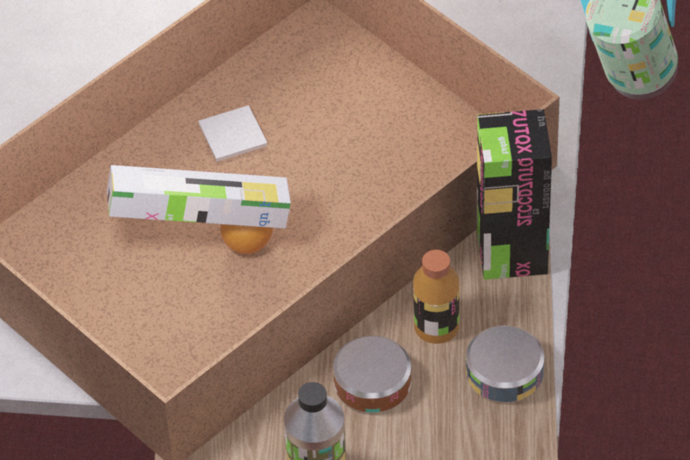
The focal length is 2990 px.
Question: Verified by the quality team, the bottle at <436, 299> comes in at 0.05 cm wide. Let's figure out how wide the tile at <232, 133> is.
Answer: ~0.06m

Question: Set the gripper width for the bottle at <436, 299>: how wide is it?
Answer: It looks closer to 0.05m, so I'd double-check that 0.05 cm.

